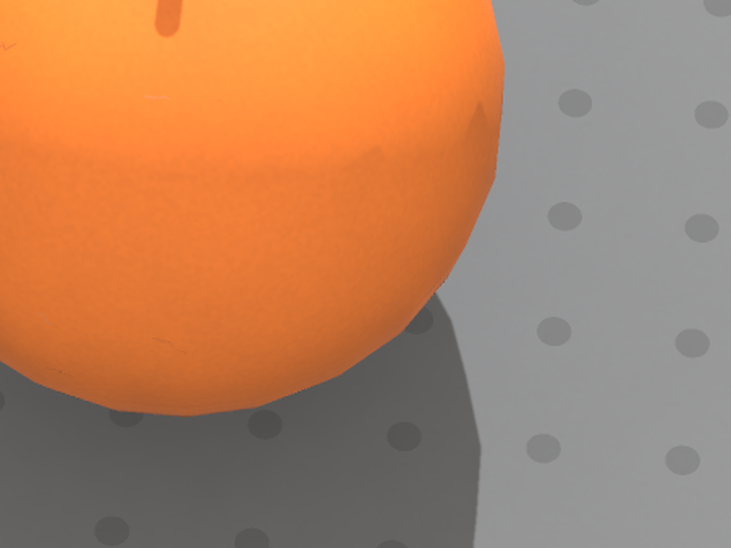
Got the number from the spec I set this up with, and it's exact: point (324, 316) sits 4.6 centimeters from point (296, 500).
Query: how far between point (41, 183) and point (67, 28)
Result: 2.1 centimeters.
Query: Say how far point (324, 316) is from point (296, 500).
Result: 4.6 centimeters.
